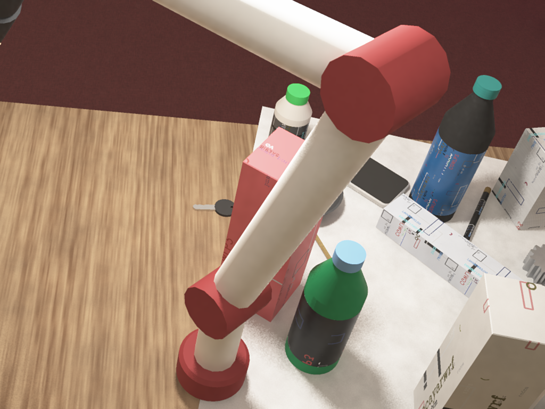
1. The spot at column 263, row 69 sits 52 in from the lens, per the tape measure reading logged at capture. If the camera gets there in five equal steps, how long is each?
Going by the figure you gave, it's 10.4 in.
